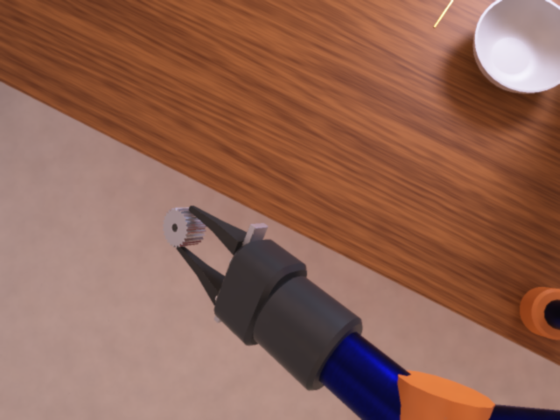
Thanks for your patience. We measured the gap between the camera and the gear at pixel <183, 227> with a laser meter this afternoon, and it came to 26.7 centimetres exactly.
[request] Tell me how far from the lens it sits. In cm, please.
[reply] 26.7
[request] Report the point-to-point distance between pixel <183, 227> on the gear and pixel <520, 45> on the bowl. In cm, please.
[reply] 47.3
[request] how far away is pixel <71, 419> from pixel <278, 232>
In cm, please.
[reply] 65.1
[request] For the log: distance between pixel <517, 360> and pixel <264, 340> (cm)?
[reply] 97.3
